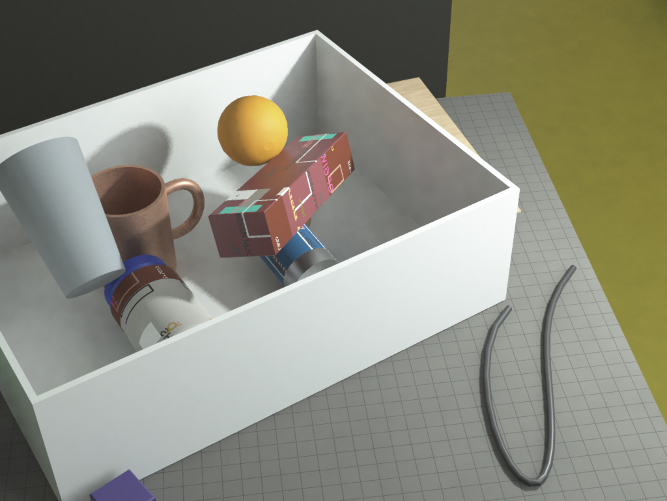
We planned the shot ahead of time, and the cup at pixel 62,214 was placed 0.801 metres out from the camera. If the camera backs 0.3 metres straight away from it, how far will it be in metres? 1.101 metres
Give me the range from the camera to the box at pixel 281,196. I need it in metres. 0.815 metres
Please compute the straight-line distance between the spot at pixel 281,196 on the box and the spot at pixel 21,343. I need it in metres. 0.253 metres
